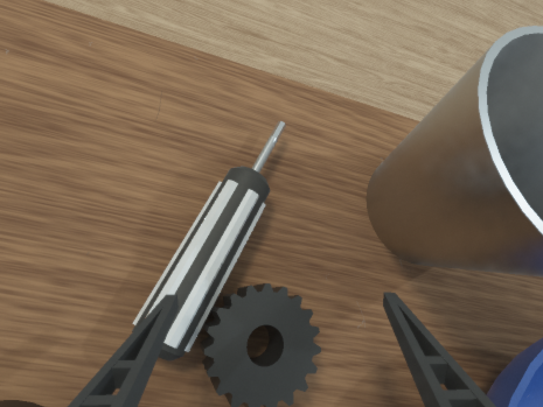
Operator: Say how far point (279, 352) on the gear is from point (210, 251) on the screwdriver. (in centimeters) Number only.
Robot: 5
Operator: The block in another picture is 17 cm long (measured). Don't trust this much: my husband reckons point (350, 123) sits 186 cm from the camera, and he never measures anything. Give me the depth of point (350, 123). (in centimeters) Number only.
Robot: 20
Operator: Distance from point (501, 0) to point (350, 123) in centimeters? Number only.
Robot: 157
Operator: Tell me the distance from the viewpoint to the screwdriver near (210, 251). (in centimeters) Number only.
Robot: 14
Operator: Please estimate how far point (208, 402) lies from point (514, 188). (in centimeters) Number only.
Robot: 13
